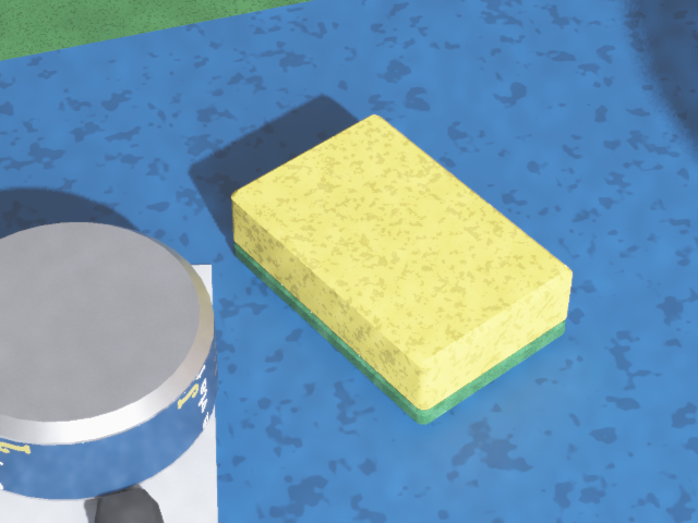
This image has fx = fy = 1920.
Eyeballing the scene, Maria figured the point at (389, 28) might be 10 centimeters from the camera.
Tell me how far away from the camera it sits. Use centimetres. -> 69.8 centimeters
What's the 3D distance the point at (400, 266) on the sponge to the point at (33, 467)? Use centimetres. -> 12.5 centimeters
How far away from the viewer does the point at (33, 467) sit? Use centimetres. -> 53.4 centimeters
